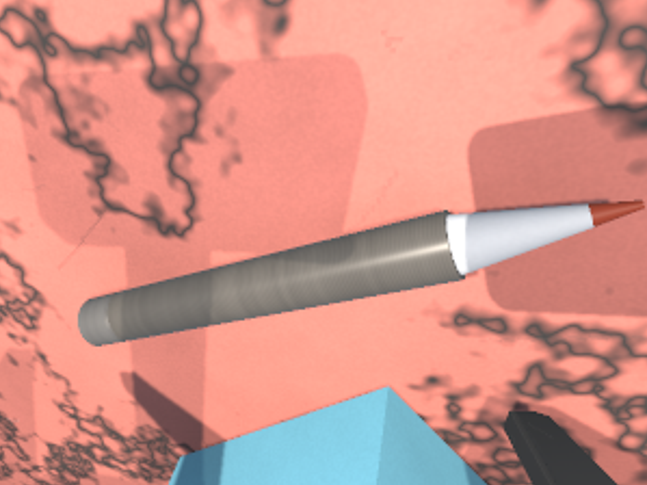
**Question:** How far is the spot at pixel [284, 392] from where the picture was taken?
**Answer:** 0.118 meters

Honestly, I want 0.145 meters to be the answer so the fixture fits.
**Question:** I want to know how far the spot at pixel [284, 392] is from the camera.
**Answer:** 0.118 meters

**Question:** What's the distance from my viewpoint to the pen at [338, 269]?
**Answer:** 0.083 meters

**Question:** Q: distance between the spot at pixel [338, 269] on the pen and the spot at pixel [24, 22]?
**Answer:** 0.062 meters

